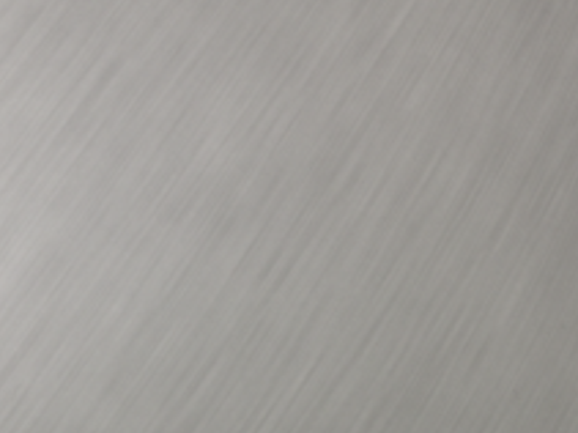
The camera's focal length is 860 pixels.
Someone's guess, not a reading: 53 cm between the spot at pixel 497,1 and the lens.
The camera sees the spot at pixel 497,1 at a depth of 30 cm.
